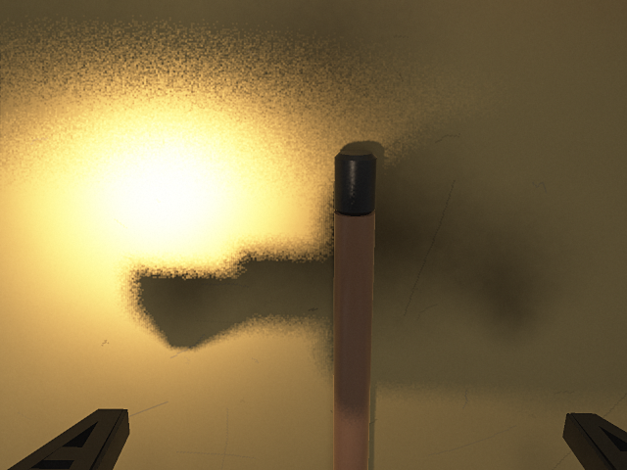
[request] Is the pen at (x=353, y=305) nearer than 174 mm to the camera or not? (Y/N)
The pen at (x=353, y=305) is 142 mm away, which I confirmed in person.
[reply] Y
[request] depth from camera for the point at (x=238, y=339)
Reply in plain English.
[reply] In camera coordinates, the point at (x=238, y=339) has a depth of 157 mm.
